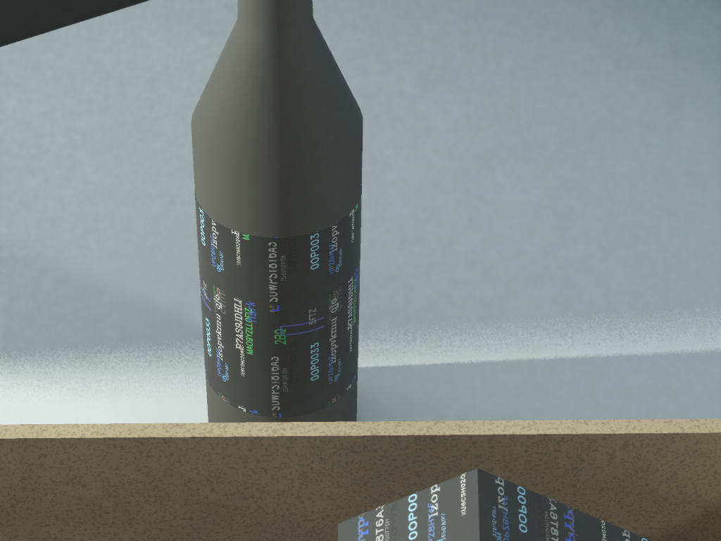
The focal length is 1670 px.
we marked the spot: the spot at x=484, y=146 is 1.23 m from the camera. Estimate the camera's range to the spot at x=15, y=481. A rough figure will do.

0.73 m

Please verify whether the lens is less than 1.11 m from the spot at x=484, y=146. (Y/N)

N

